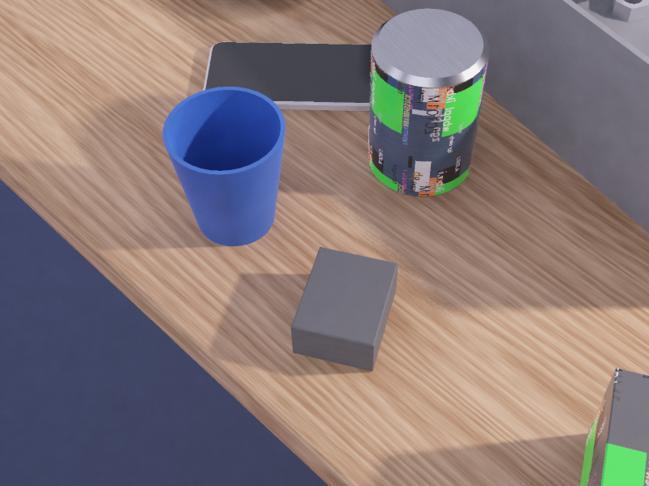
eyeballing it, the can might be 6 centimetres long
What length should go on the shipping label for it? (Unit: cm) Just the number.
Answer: 13
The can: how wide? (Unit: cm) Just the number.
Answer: 7
